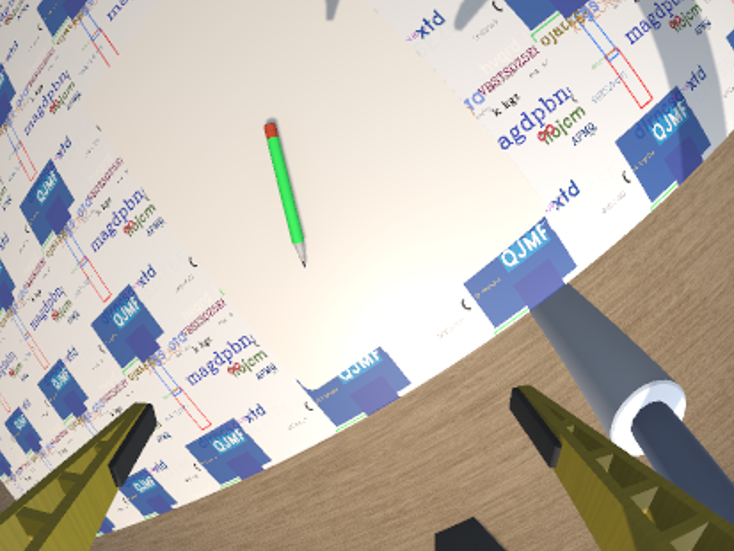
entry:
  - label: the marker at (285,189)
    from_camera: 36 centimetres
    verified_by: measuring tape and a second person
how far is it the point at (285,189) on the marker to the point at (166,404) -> 29.1 centimetres.
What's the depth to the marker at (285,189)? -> 36 centimetres.
